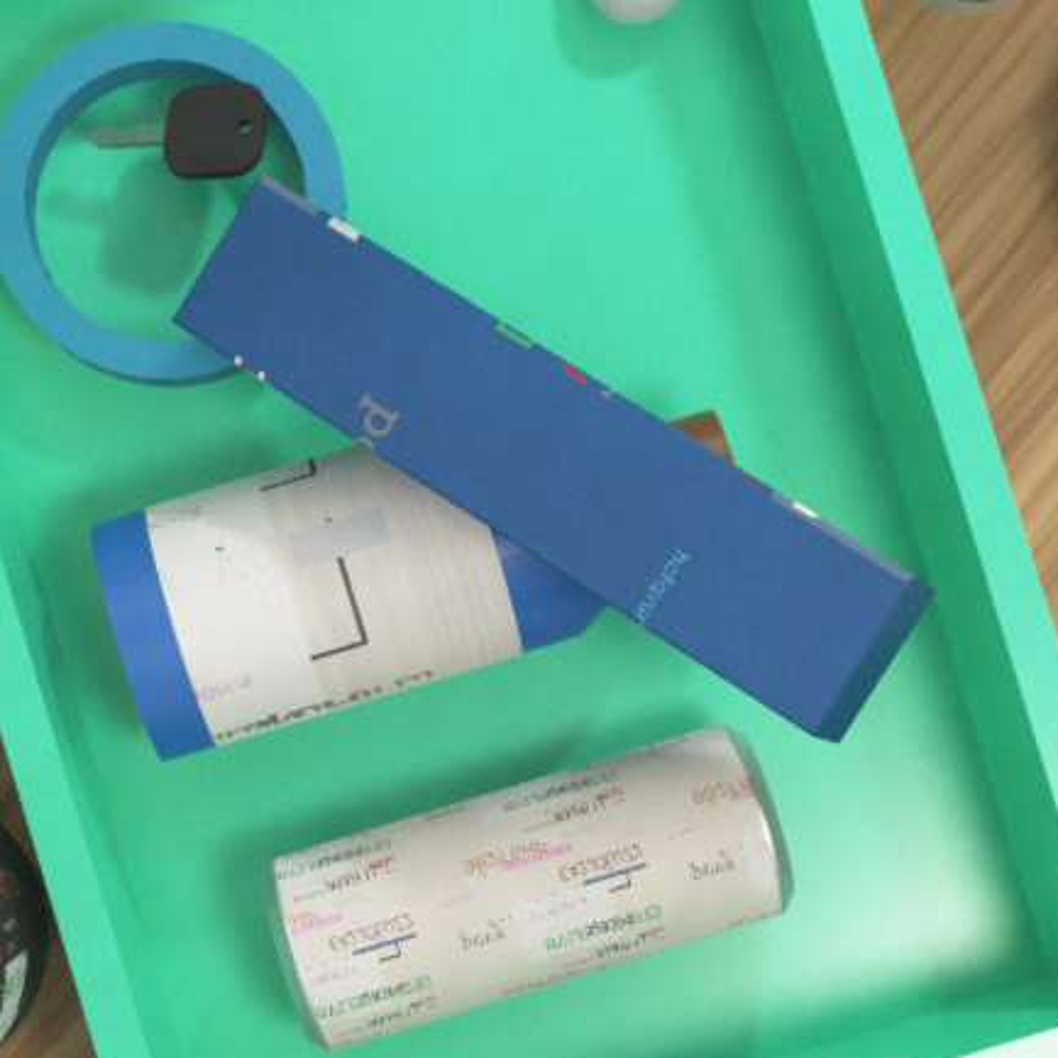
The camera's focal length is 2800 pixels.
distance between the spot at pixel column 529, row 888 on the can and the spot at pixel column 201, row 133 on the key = 8.6 in
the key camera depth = 29.4 in
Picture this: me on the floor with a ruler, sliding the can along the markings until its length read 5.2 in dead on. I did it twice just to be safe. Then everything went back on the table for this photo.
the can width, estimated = 2 in
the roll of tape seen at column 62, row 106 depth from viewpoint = 29.6 in
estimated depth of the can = 28.2 in
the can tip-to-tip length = 5.2 in
